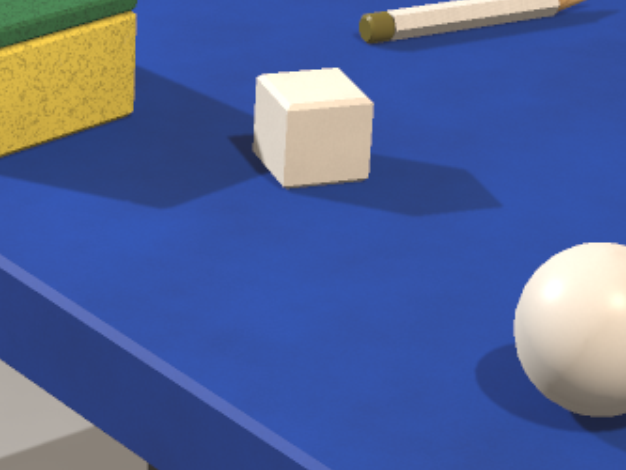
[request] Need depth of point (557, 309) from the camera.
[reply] about 592 mm
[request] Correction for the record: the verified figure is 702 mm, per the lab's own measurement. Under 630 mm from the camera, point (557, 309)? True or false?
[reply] false
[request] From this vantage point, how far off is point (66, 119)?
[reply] about 874 mm
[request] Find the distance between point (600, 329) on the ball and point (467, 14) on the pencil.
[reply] about 308 mm
